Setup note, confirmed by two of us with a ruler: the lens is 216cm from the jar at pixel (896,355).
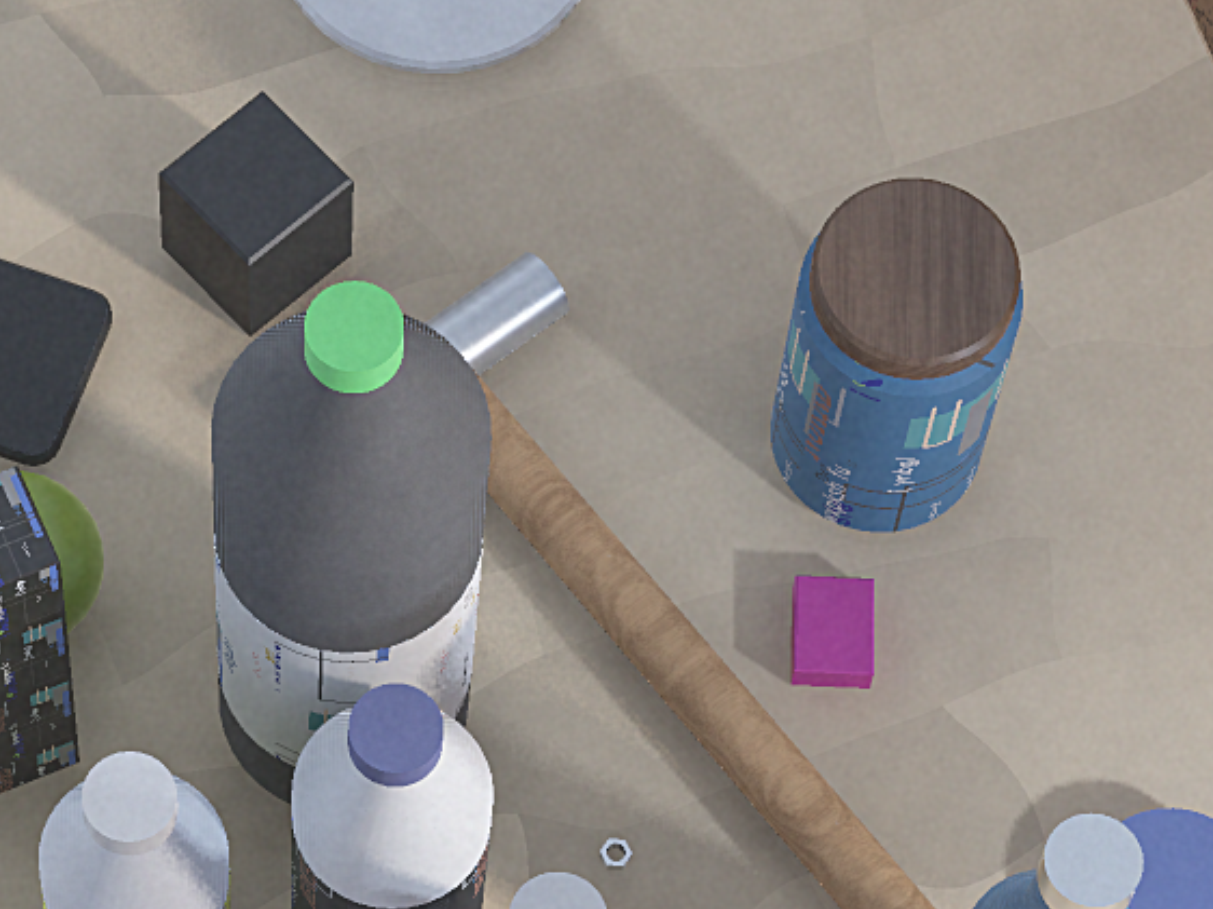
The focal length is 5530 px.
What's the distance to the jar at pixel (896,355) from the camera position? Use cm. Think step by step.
Depth = 216.0 cm (your figure)
No estimate is needed, so the answer is 216.0 cm.
